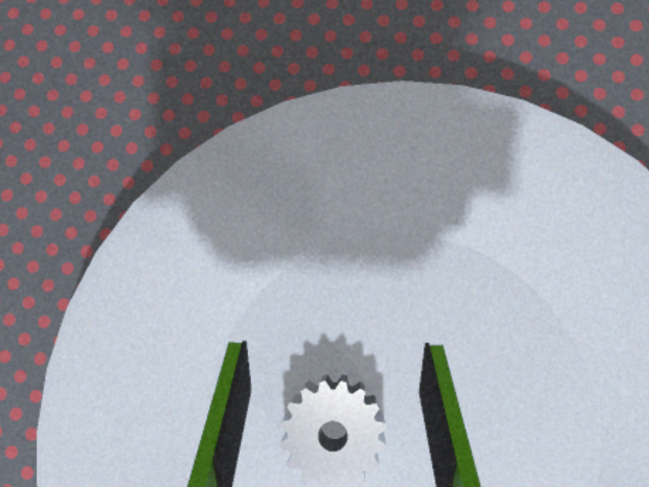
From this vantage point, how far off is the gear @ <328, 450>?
Approximately 156 millimeters.
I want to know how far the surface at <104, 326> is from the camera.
Approximately 166 millimeters.
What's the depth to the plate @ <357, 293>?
Approximately 174 millimeters.
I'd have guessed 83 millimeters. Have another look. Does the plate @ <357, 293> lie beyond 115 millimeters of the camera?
Yep.
